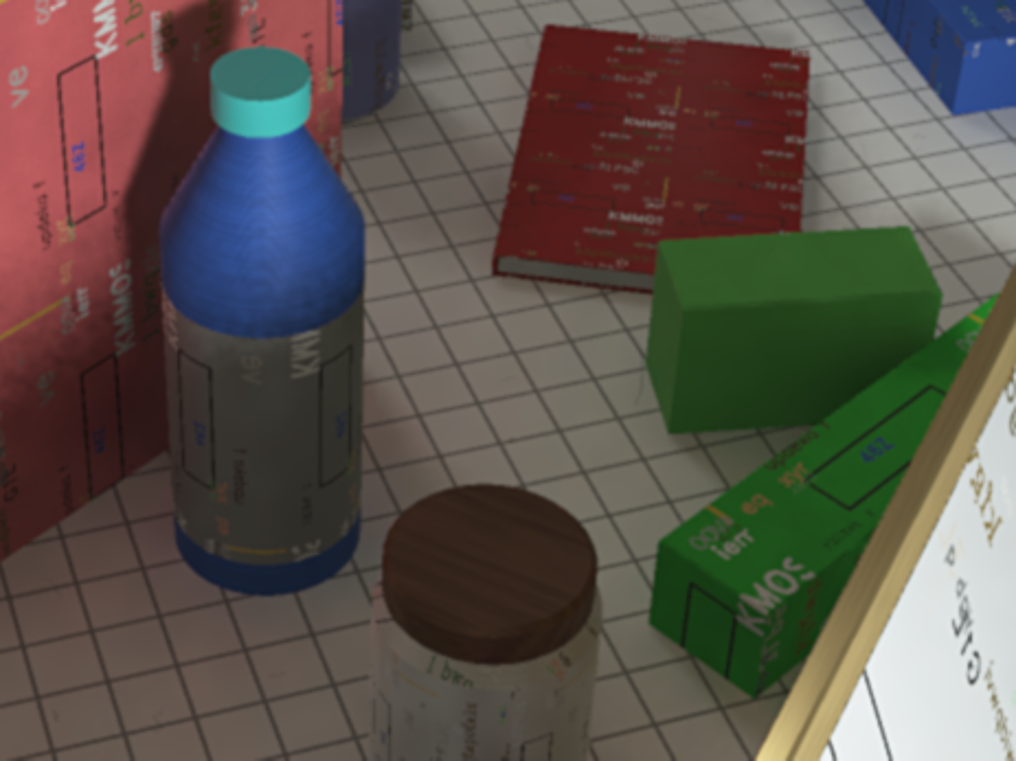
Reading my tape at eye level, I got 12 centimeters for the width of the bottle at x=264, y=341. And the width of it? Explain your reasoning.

Physical span = 12.0 cm, as given
So the width is 12.0 cm.
